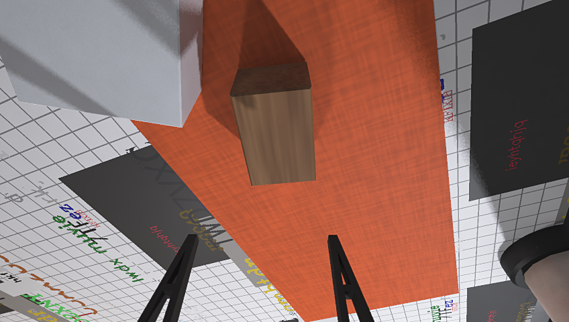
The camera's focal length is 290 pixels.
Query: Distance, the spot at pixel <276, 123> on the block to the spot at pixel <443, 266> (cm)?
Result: 27.9 cm
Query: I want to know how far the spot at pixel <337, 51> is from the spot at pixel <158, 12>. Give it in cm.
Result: 10.2 cm
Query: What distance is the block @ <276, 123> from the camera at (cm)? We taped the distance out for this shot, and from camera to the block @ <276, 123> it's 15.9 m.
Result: 15.9 m can't be right. It looks like about 15.9 cm.
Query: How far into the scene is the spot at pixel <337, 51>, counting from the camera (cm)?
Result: 17.3 cm
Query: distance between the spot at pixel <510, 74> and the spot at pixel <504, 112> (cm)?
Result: 2.9 cm
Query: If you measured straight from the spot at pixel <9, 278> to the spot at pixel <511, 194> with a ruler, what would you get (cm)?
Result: 53.1 cm
